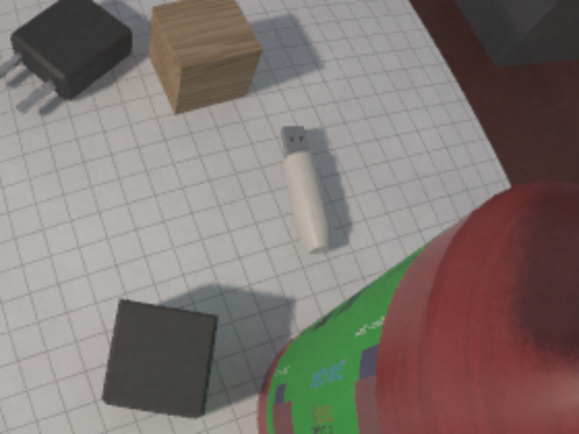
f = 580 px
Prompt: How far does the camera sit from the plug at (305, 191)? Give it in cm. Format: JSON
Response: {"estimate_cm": 19.9}

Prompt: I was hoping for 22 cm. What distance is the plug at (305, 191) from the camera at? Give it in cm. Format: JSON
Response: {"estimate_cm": 19.9}

